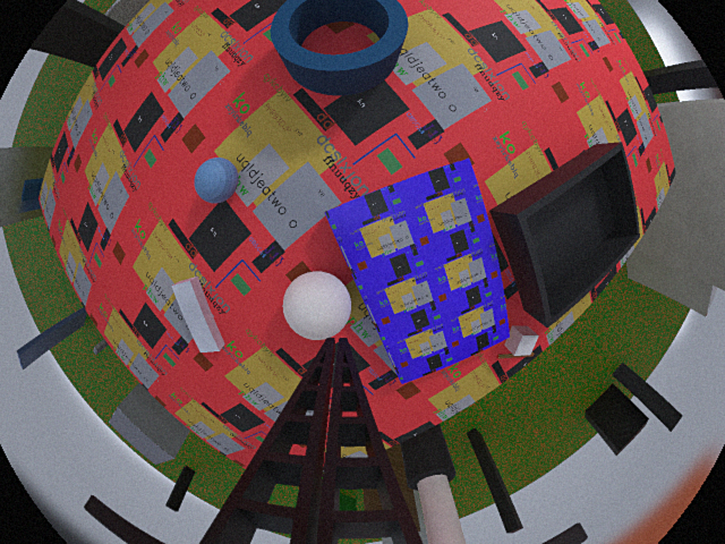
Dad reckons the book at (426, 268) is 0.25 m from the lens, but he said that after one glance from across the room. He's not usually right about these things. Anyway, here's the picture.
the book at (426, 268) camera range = 0.201 m
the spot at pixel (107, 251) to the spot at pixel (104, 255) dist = 0.011 m
